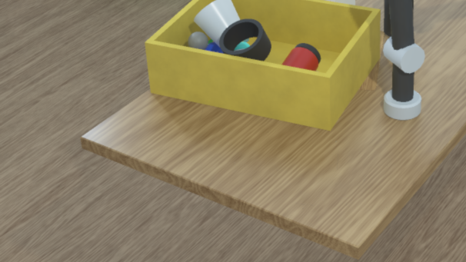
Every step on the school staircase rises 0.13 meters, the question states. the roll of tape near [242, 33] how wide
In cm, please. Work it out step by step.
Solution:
Depth ≈ 194.9 cm
Opposite edges: (222, 33), (270, 42)
Size in the image = √((270 - 222)² + (42 - 33)²) = 49 px
Focal length ≈ 980 px
True size = depth × size in the image / focal length = 194.9 × 49 / 980 = 9.7 cm
